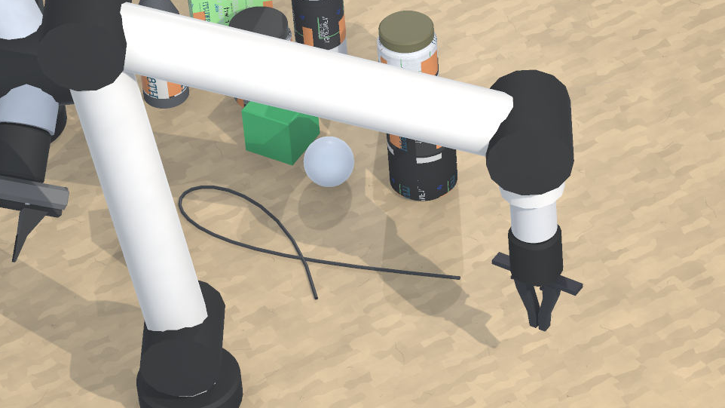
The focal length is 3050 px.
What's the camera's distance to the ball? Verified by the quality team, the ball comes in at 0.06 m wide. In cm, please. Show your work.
True span = 6.0 cm (as stated)
Edges: (304, 161), (353, 161)
Apparent span = 353 − 304 = 49 px
Depth = focal length × true span / apparent span = 3050 × 6.0 / 49 = 373.5 cm
